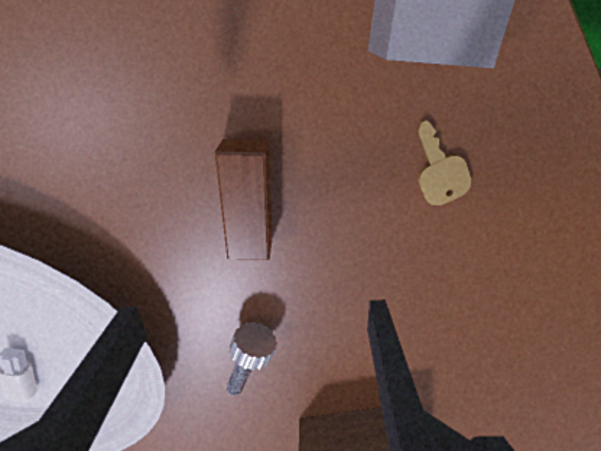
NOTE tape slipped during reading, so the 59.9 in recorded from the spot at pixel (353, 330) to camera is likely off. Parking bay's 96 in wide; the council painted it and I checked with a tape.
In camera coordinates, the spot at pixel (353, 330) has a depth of 9.4 in.
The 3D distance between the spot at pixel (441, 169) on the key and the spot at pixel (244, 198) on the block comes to 4 in.
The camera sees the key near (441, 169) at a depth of 6.9 in.
